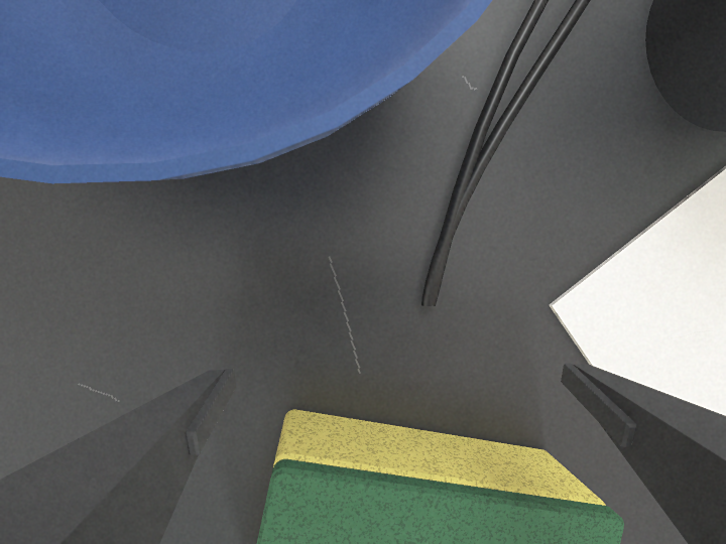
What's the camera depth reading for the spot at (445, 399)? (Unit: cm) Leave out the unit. 14
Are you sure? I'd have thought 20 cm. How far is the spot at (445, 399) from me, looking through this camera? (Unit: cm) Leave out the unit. 14
